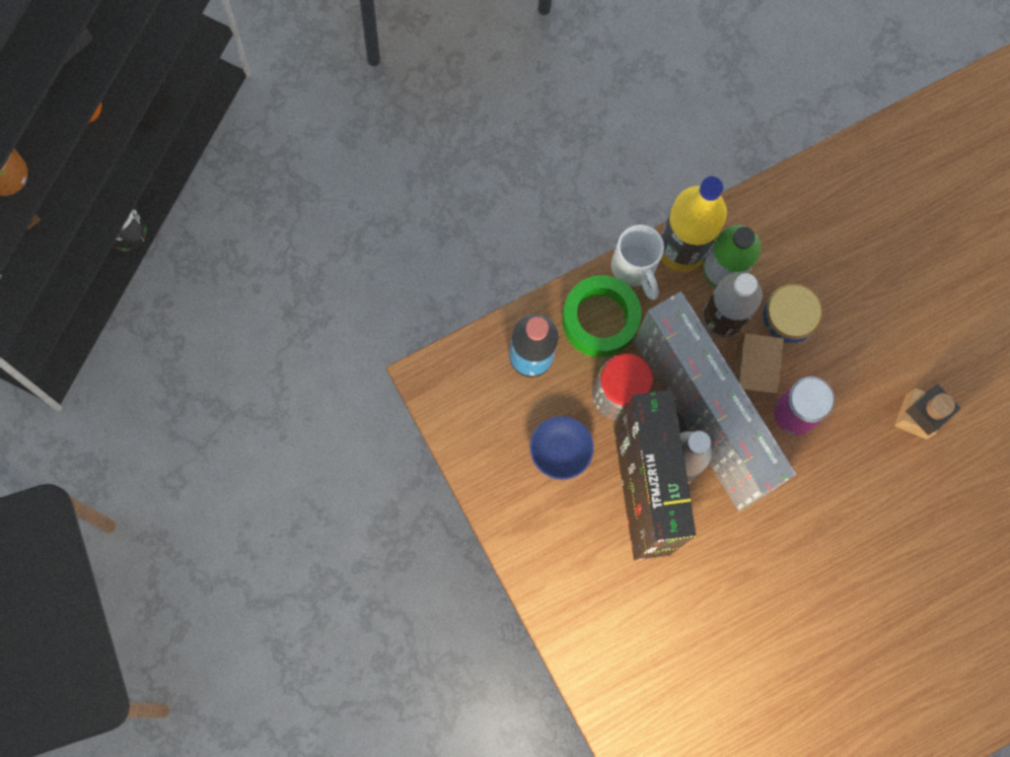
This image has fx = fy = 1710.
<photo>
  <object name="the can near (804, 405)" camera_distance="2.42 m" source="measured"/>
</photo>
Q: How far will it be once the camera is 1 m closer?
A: Going by the figure you gave, it's 1.42 m.
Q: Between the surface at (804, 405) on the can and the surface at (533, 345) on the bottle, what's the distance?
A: Straight-line distance, the surface at (804, 405) on the can to the surface at (533, 345) on the bottle: 0.39 m.
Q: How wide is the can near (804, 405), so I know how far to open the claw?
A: The width across the can near (804, 405) works out to 0.06 m.
